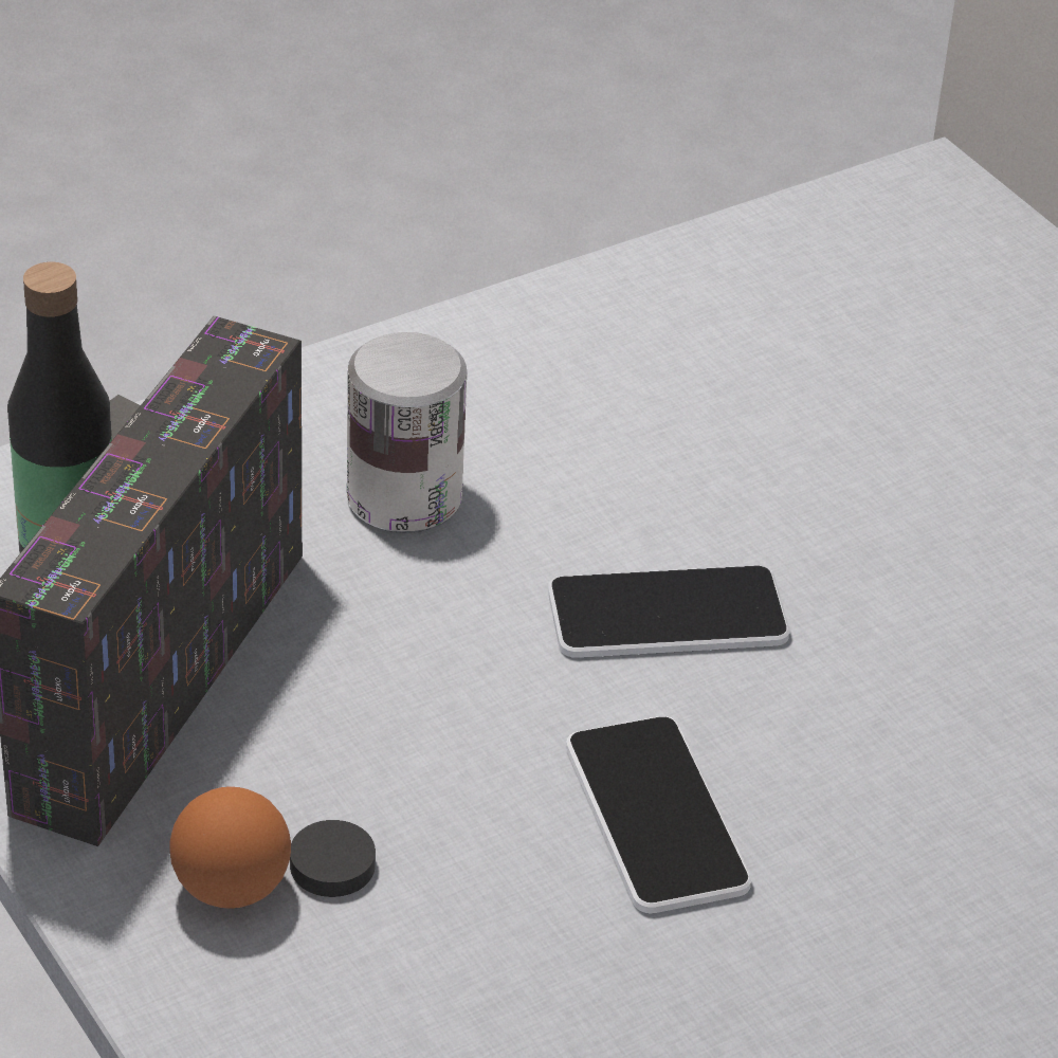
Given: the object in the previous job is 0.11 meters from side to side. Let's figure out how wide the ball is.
0.07 meters
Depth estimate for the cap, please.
1.73 meters
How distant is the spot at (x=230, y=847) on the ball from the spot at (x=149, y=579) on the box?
0.16 meters
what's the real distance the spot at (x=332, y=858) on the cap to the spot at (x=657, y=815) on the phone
0.19 meters
